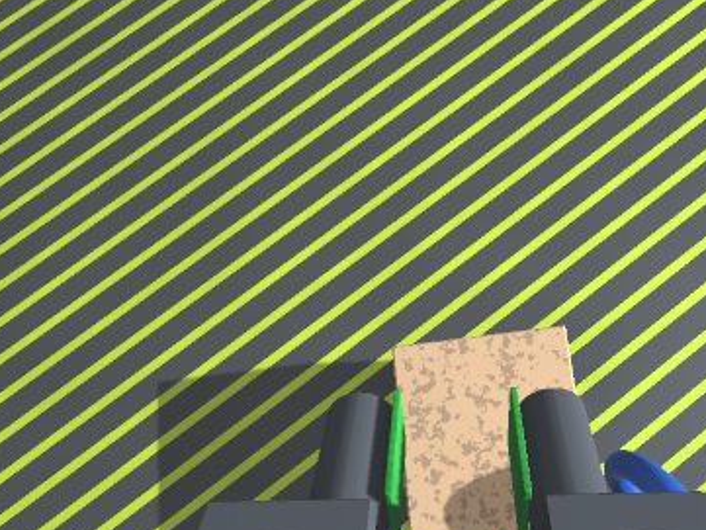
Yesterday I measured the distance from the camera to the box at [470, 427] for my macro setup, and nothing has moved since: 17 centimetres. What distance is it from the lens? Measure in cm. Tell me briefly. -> Using the given value, 17 centimetres.
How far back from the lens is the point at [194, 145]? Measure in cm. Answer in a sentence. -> The camera is 27.9 centimetres from the point at [194, 145].
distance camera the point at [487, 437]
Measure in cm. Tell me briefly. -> Depth: 16.8 centimetres.
